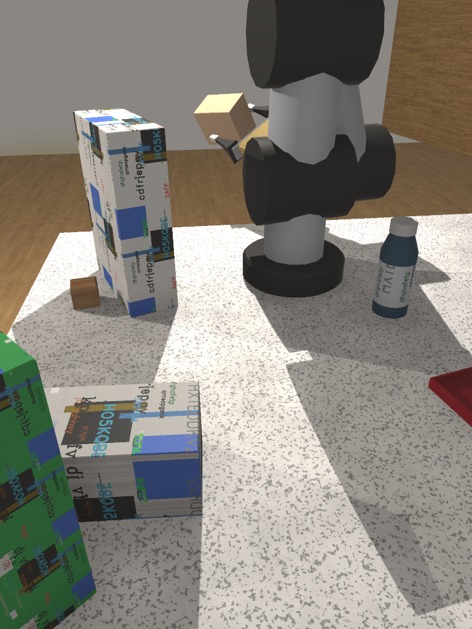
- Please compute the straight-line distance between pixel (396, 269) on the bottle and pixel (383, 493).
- About 0.275 meters
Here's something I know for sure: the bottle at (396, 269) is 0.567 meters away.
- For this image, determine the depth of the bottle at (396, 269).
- 0.567 meters
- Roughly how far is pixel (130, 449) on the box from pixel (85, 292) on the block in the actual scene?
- About 0.327 meters
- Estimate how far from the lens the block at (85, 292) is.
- About 0.614 meters
